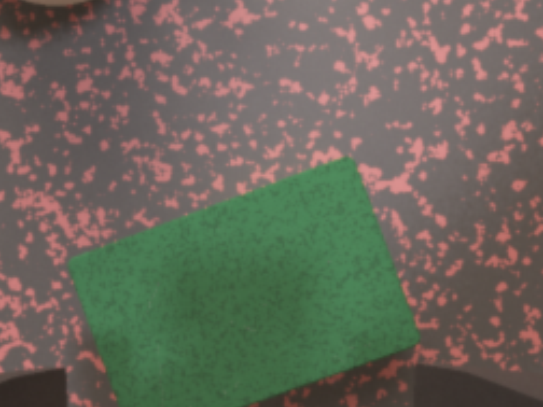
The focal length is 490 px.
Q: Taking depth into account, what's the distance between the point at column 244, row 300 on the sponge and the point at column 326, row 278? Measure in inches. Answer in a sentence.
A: From the point at column 244, row 300 on the sponge to the point at column 326, row 278 it is 1.1 inches.
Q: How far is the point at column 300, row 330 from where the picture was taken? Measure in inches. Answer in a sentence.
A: The point at column 300, row 330 is at a depth of 6.5 inches.
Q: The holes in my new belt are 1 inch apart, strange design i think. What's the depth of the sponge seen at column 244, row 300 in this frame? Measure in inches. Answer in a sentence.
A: The z-distance from the camera to the sponge seen at column 244, row 300 is 6.5 inches.
